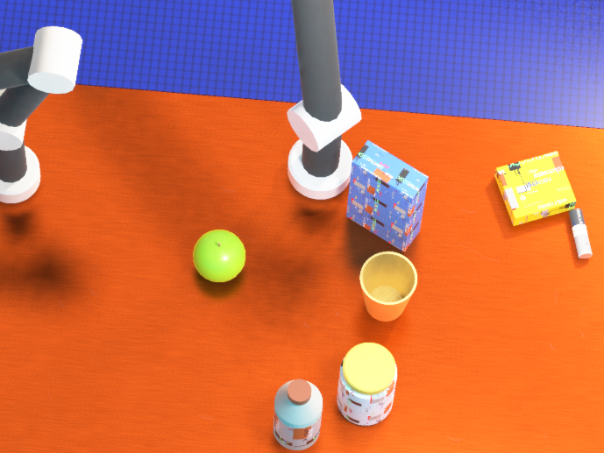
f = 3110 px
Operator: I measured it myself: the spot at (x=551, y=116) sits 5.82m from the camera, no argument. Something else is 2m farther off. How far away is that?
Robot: 7.82m
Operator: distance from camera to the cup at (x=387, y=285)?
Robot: around 4.82m
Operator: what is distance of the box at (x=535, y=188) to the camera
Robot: around 4.87m
